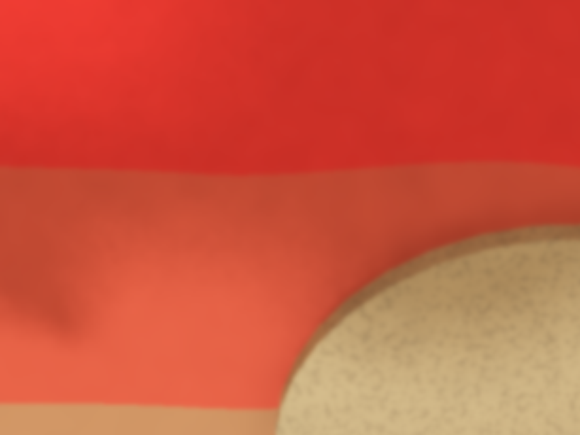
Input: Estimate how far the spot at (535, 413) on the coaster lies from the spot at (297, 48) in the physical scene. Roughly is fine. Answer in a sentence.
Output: The distance from the spot at (535, 413) on the coaster to the spot at (297, 48) is 8 cm.
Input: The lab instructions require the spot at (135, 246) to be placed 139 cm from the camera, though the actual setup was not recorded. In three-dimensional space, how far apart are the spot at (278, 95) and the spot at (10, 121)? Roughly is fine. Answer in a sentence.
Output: The segment joining the spot at (278, 95) and the spot at (10, 121) has a length of 4 cm.
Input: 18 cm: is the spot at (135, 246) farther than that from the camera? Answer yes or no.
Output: No
